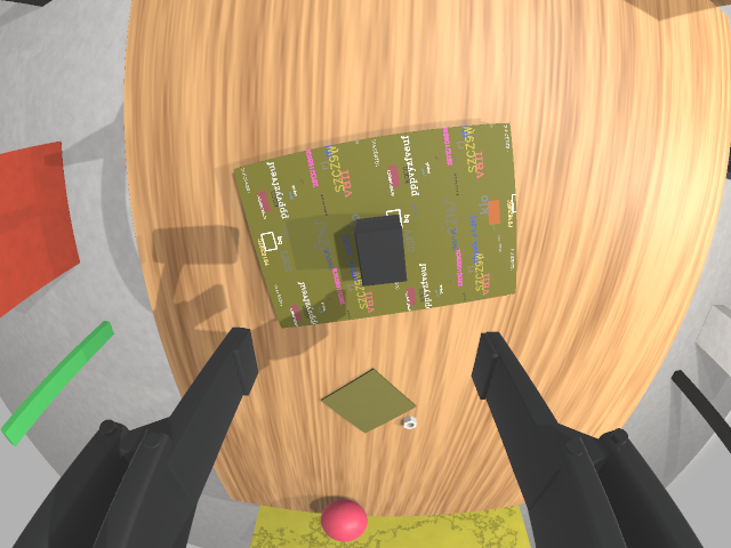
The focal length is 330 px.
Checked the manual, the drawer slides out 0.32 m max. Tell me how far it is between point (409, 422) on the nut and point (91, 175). 1.565 m
